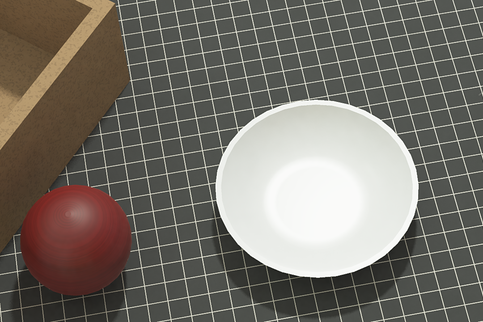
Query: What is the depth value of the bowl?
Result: I'd say 0.763 metres.
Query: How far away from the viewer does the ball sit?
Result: About 0.692 metres from the camera.
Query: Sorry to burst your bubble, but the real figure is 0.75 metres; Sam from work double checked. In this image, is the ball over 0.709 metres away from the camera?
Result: Yes.
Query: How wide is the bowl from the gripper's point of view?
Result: 0.118 metres
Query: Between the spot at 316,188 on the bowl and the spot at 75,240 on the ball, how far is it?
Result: It comes to 0.156 metres.
